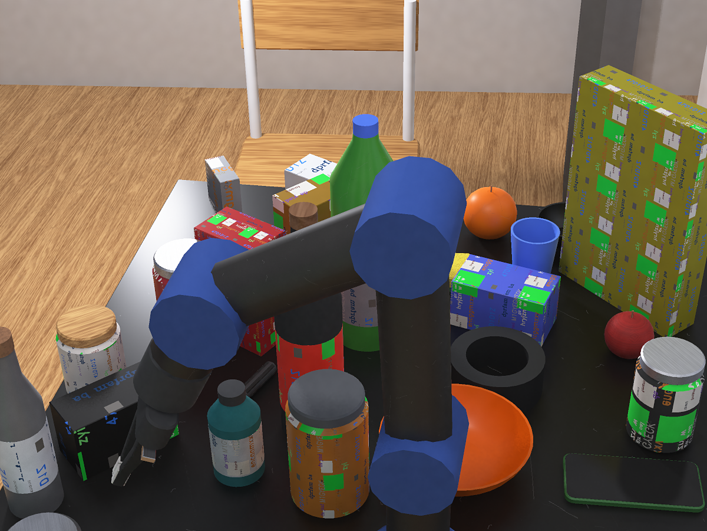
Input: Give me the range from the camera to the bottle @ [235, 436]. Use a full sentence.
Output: Measured from the camera, the bottle @ [235, 436] is 1.23 m away.
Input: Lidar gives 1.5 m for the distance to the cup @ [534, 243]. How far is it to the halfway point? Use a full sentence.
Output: That would be 0.75 m.
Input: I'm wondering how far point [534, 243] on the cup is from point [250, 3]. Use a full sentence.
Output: The straight-line distance between point [534, 243] on the cup and point [250, 3] is 1.37 m.
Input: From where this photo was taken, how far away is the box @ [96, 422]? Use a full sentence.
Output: The distance from the camera to the box @ [96, 422] is 1.26 m.
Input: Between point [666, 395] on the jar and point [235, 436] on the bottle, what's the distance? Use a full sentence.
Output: Taking depth into account, point [666, 395] on the jar and point [235, 436] on the bottle are 0.48 m apart.
